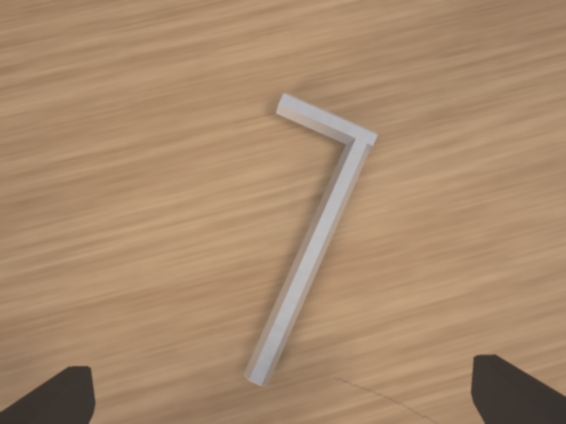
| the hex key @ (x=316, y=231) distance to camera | 0.137 m |
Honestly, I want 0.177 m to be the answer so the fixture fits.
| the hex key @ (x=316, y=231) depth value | 0.137 m |
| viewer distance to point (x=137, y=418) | 0.134 m |
